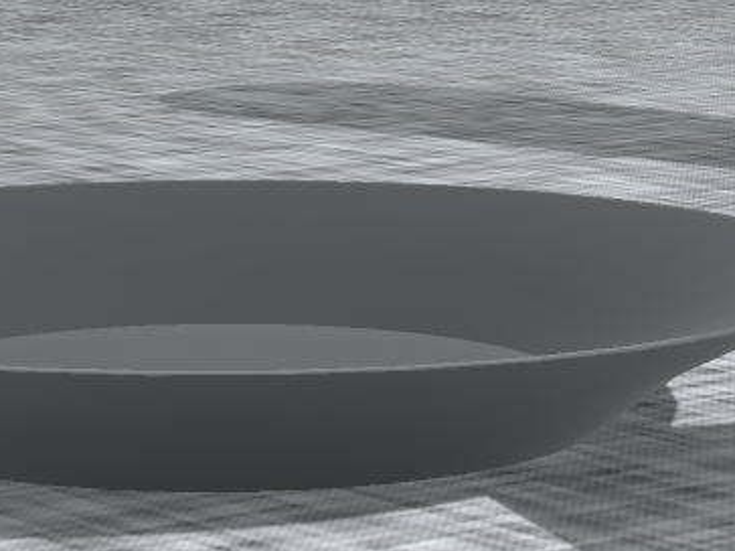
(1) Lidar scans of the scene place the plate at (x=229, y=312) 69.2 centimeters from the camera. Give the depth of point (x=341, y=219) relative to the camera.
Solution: 71.7 centimeters.
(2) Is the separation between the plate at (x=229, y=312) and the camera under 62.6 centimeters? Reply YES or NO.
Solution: NO
